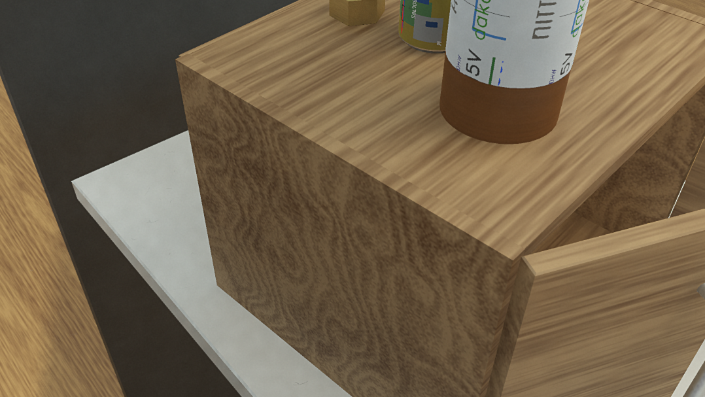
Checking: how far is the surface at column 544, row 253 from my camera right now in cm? Approx. 35.4 centimeters.
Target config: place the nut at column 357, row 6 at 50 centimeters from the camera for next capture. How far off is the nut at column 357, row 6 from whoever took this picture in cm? Approx. 52.1 centimeters.
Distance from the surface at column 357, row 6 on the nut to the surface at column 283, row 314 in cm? Approx. 25.6 centimeters.
